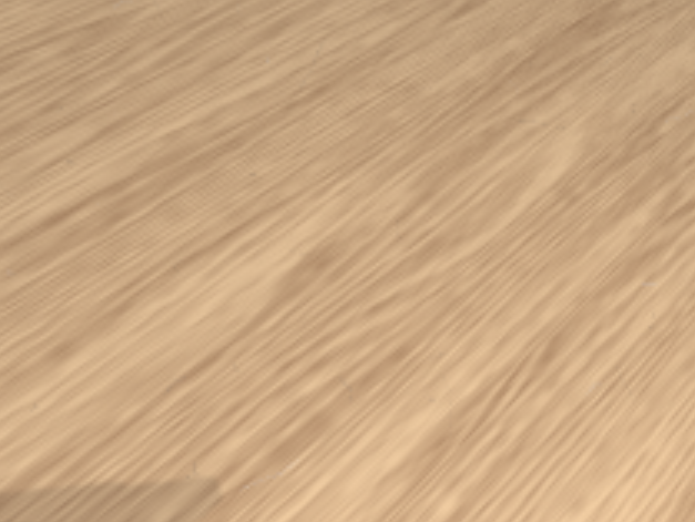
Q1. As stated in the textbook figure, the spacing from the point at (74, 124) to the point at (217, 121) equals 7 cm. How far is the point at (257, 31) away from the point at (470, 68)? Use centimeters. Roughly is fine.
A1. 13

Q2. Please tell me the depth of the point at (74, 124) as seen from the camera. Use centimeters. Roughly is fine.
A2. 48

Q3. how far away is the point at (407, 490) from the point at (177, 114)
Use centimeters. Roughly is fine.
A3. 25

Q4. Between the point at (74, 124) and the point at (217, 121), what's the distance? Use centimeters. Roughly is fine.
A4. 7

